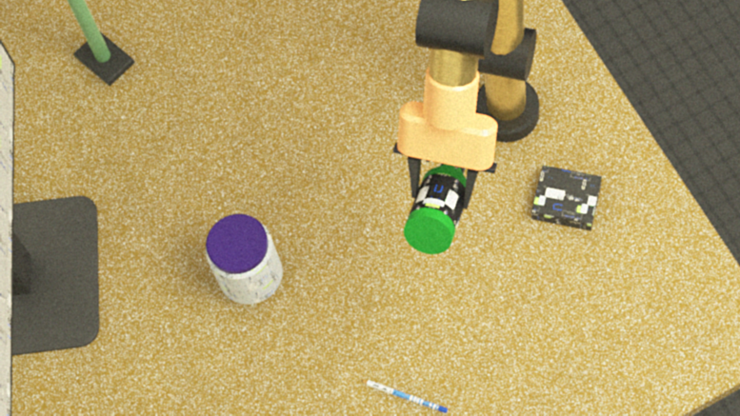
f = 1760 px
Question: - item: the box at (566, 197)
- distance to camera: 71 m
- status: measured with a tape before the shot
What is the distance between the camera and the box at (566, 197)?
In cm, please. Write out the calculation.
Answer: 71 m can't be right, so I'll go by the picture.
True size: about 8.2 cm
Endpoints: (536, 191), (596, 203)
Apparent size = sqrt((596 - 536)^2 + (203 - 191)^2) = 61 px
Distance = focal length * true size / apparent size = 1760 * 8.2 / 61 = 236.6 cm
